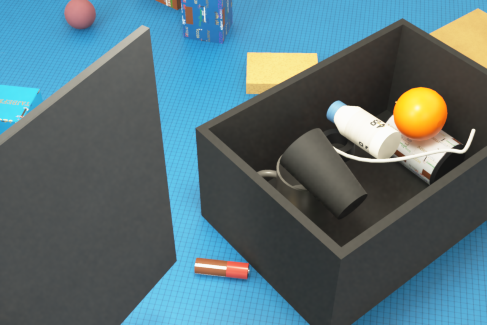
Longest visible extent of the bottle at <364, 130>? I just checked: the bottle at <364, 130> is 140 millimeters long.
140 millimeters
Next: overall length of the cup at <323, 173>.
149 millimeters
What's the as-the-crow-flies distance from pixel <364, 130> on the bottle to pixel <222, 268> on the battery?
336 millimeters
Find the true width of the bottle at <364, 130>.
56 millimeters
